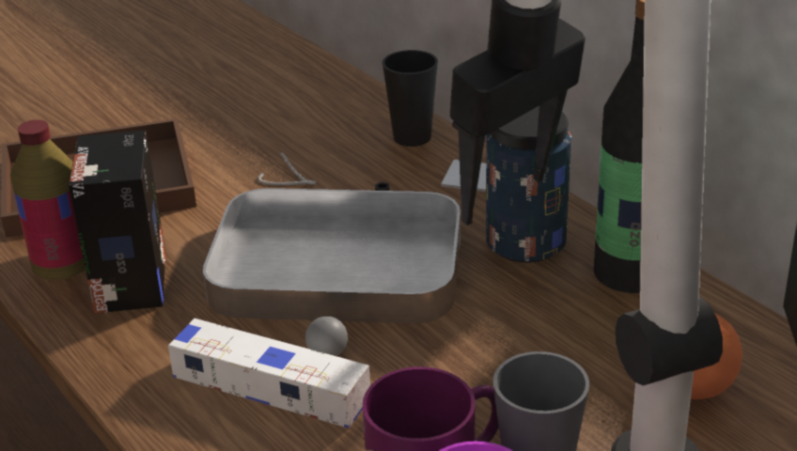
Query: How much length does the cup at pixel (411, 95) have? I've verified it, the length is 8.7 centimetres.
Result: 8.7 centimetres.
